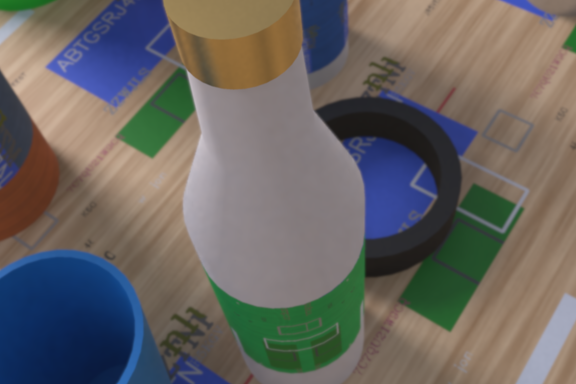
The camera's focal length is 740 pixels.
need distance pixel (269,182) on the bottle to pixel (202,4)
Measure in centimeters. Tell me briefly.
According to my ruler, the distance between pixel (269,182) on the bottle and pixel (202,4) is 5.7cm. Straight line: 5.7 cm.
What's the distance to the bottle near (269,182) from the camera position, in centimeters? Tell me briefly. 19.9 cm.
